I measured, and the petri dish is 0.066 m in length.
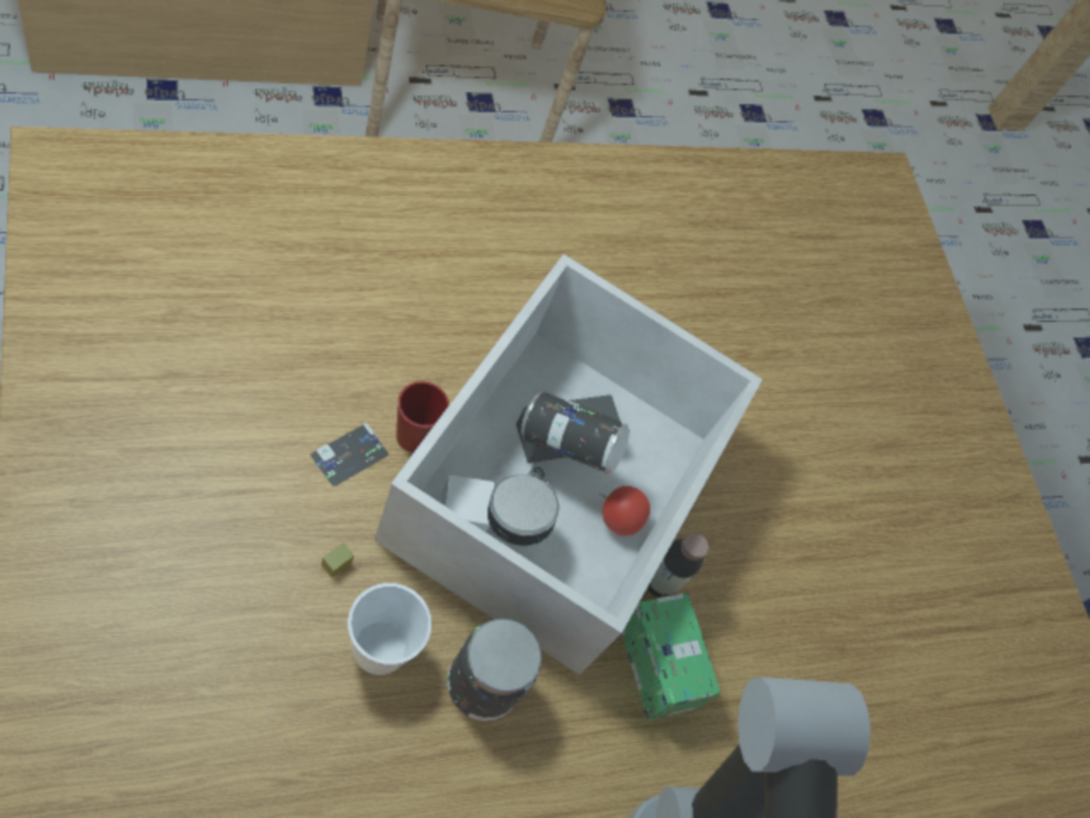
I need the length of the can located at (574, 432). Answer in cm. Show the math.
Distance ≈ 139.9 cm
Endpoints: (527, 412), (624, 451)
Apparent size = √((624 − 527)² + (451 − 412)²) = 105 px
Focal length ≈ 1140 px
Actual size = distance × apparent size / focal length = 139.9 × 105 / 1140 = 12.9 cm
